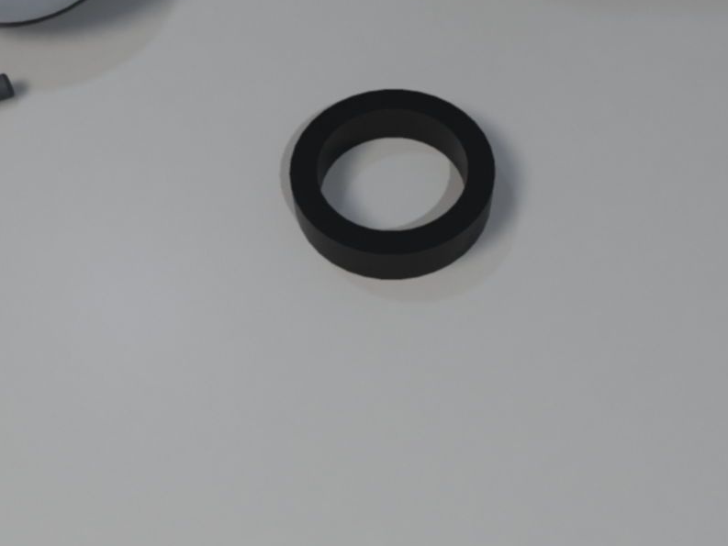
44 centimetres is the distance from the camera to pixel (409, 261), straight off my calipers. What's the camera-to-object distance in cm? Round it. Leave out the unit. 44
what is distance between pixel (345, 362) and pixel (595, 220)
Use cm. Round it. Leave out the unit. 15
